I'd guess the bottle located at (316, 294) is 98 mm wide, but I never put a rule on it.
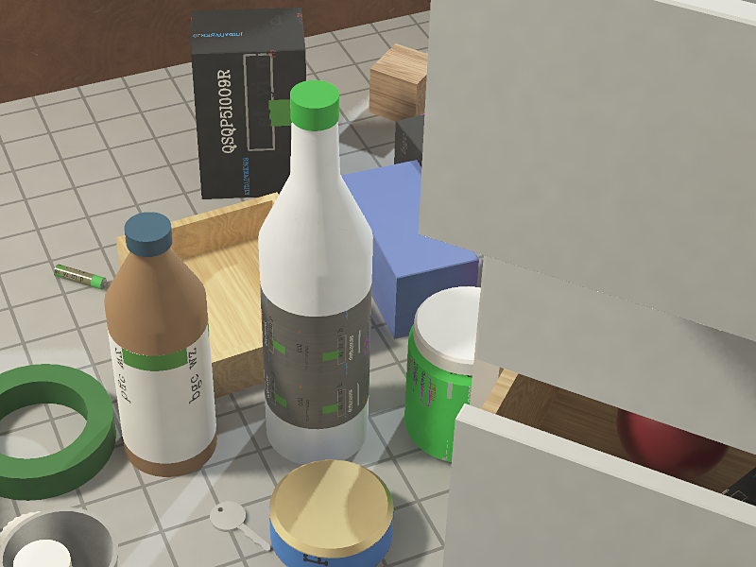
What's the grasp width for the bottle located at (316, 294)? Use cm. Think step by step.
Distance from the camera: about 97.2 cm
Edges: (260, 272), (371, 272)
Size in pixels = 371 - 260 = 111 px
Focal length: about 1470 px
True size = distance from the camera * size in pixels / focal length = 97.2 * 111 / 1470 = 7.3 cm
